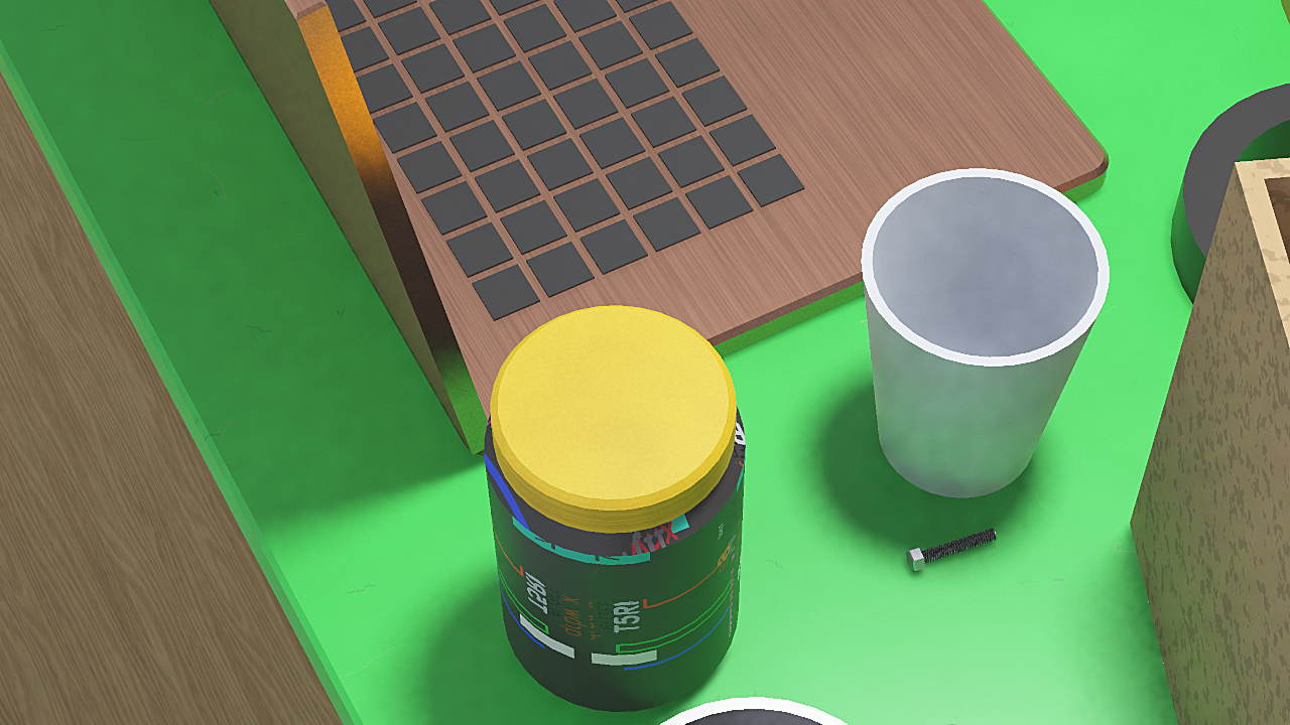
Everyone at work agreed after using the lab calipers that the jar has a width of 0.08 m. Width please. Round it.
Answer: 0.08 m.
